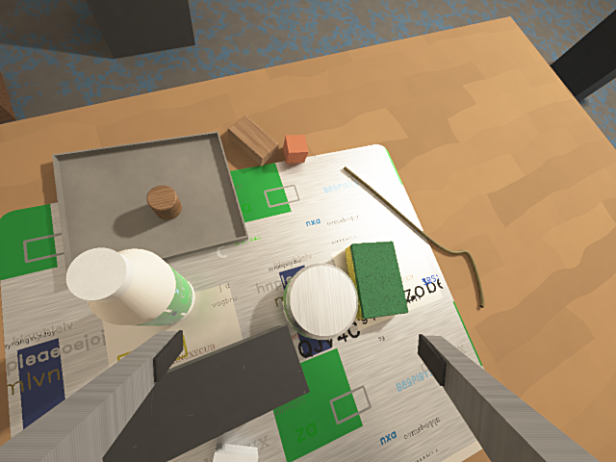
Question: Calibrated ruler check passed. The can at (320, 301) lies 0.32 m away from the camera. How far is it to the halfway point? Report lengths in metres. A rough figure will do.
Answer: 0.16

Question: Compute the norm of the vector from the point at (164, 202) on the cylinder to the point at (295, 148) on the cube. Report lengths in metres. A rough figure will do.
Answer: 0.18

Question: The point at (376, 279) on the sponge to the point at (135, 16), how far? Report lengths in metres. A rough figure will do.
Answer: 1.46

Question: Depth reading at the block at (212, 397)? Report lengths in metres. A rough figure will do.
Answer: 0.24

